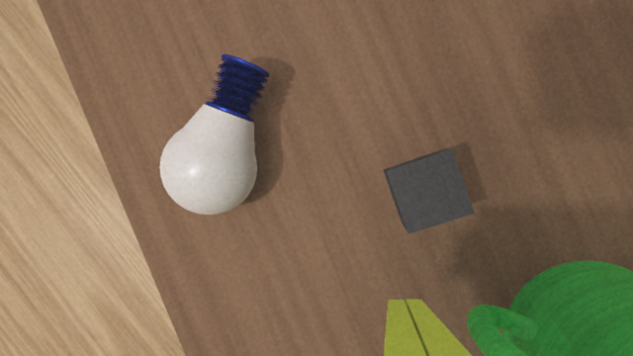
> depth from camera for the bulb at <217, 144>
It's about 0.169 meters away.
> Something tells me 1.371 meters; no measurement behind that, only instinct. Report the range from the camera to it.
The camera is 0.169 meters from the bulb at <217, 144>.
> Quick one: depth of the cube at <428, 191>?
Looks like 0.168 meters.
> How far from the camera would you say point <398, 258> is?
0.202 meters, roughly.
